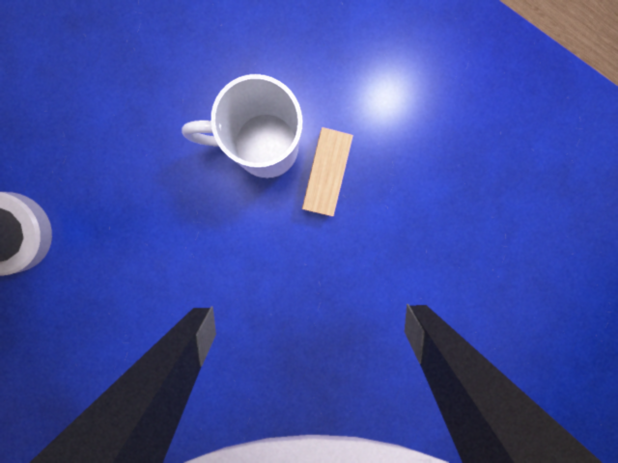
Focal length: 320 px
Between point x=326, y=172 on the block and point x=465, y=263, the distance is 20.7 cm.
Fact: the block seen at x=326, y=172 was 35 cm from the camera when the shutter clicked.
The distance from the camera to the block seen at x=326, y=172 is 35 cm.
